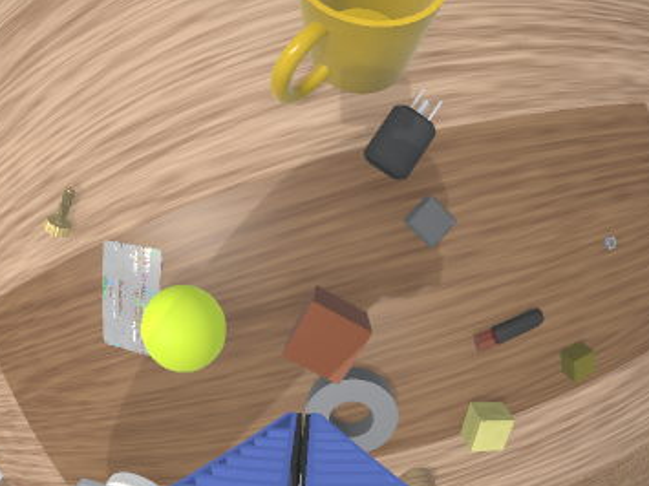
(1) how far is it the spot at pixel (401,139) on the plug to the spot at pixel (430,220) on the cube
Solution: 50 millimeters.
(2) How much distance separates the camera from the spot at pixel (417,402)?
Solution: 242 millimeters.
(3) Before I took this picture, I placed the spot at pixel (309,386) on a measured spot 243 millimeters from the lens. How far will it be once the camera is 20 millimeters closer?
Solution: 223 millimeters.
